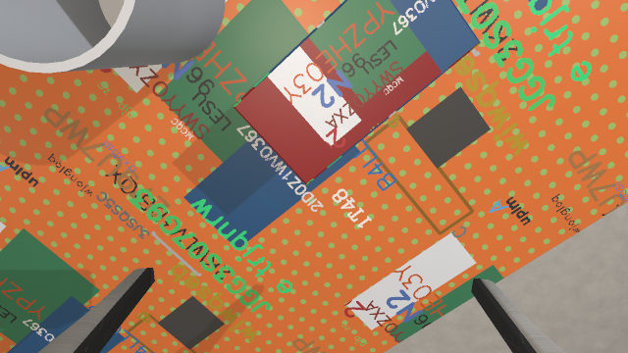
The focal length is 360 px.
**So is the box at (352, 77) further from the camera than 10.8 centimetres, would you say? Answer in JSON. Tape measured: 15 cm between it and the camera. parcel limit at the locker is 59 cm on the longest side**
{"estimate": true}

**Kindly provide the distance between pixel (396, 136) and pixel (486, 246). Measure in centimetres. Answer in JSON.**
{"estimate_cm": 11}

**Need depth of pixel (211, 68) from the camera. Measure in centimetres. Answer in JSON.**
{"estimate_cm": 22.8}

